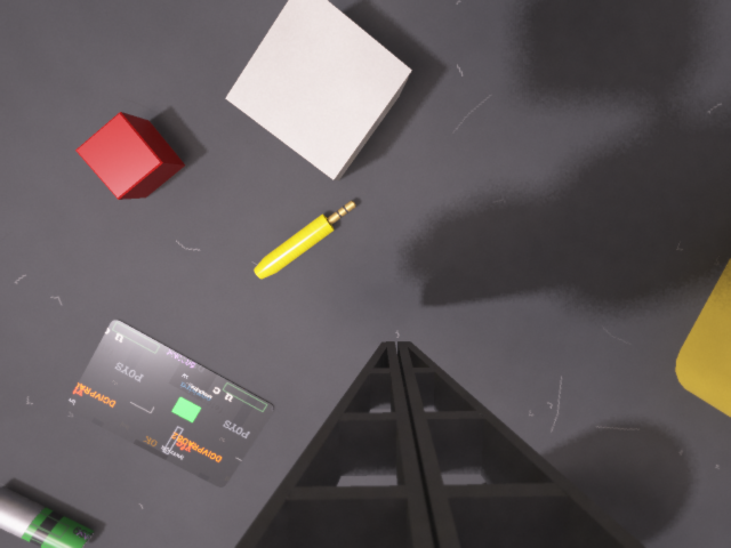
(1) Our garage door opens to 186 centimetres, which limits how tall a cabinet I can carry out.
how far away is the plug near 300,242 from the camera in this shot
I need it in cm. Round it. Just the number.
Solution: 18
